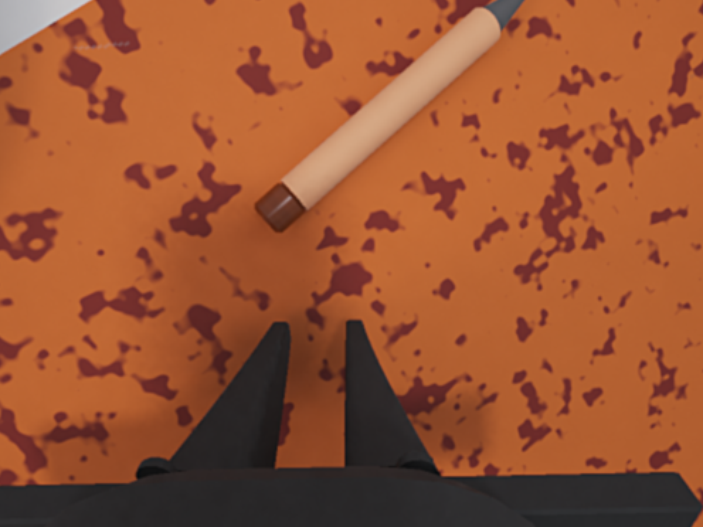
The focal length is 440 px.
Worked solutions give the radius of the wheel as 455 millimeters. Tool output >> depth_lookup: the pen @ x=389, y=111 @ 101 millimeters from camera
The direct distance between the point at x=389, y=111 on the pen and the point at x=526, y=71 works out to 45 millimeters.
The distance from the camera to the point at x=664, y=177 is 132 millimeters.
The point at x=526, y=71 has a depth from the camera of 117 millimeters.
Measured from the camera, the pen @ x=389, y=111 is 101 millimeters away.
